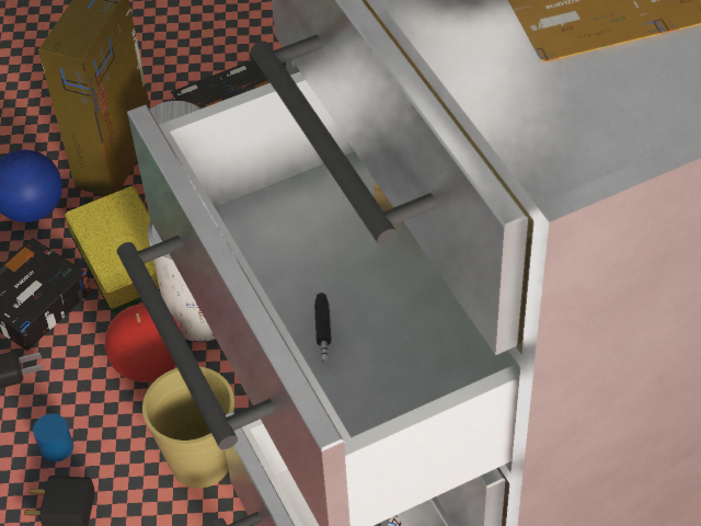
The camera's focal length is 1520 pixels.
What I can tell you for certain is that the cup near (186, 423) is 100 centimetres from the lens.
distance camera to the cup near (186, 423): 100 centimetres.
